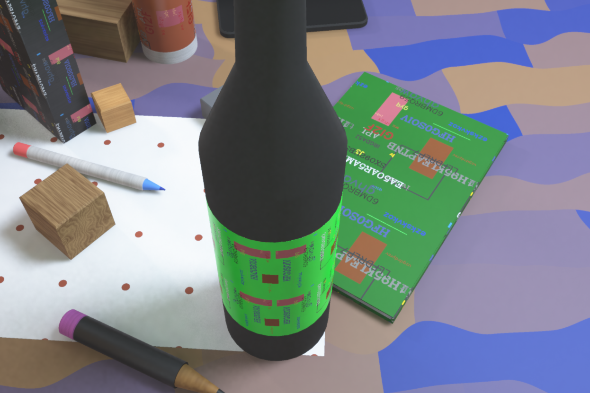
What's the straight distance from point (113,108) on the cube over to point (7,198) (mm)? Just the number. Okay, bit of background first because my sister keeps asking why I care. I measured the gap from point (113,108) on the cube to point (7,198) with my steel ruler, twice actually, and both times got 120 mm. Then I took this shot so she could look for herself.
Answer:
120
